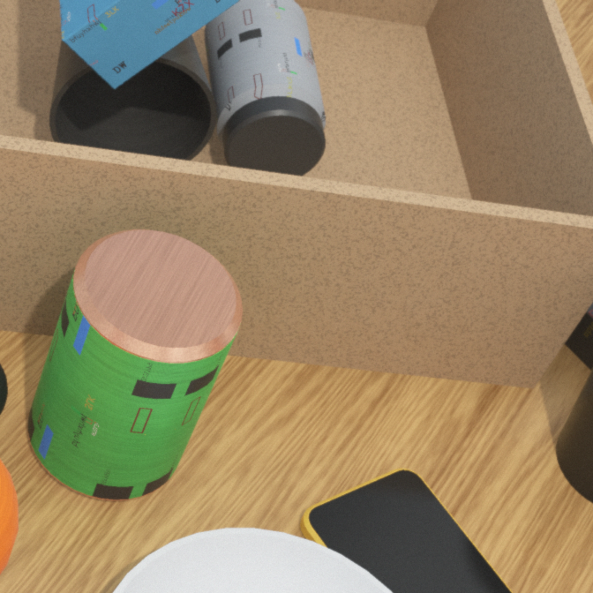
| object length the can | 12.6 cm. |
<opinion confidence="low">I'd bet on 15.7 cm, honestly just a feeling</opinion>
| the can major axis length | 12.6 cm. |
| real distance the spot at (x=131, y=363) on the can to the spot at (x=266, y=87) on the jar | 25.8 cm. |
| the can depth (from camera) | 66.7 cm. |
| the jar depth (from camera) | 87 cm. |
